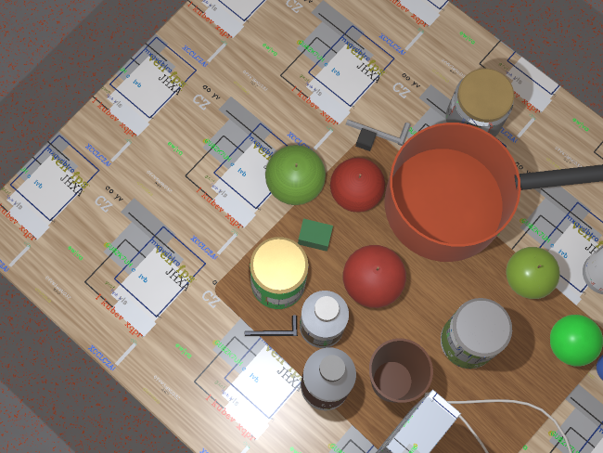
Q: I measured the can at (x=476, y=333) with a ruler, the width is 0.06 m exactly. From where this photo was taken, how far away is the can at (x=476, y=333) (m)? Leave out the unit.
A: 1.21
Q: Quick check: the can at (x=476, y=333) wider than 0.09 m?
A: no
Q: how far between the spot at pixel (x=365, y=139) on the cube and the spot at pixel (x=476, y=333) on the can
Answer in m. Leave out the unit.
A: 0.28
